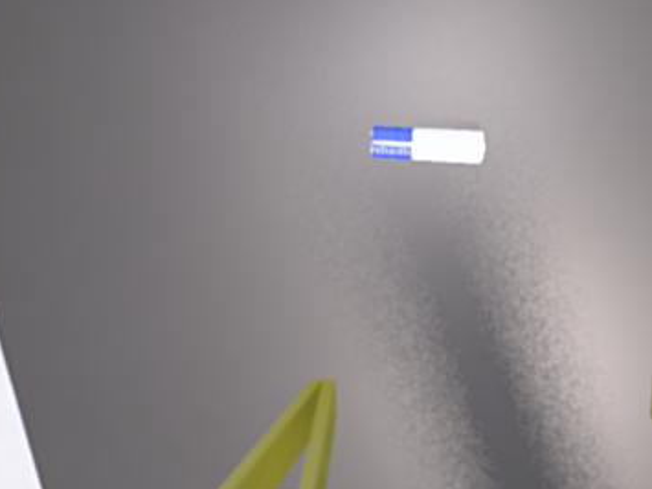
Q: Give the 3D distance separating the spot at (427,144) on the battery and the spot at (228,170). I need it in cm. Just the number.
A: 9.6
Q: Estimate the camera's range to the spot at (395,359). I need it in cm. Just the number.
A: 40.8
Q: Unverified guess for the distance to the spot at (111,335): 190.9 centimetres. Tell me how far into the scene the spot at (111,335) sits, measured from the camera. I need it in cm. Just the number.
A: 42.2
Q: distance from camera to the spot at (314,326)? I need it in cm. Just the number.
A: 40.9
